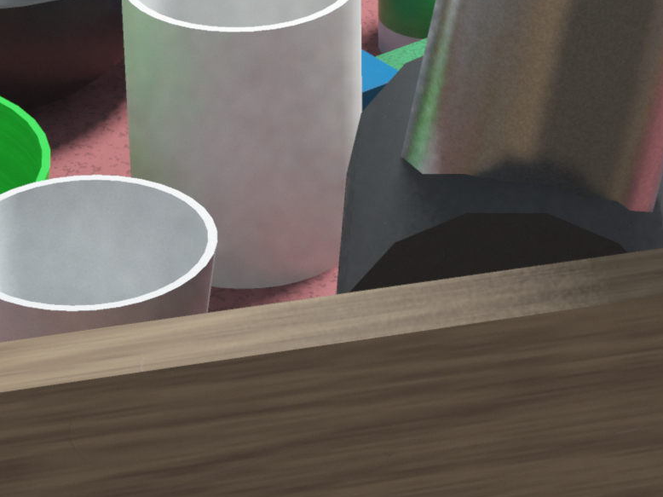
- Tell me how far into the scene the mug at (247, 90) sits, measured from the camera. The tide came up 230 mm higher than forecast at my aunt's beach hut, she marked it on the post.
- The depth of the mug at (247, 90) is 1183 mm.
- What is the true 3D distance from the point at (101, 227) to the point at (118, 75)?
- From the point at (101, 227) to the point at (118, 75) it is 266 mm.
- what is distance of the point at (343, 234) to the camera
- The camera sees the point at (343, 234) at a depth of 1050 mm.
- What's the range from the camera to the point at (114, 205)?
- The depth at the point at (114, 205) is 1119 mm.
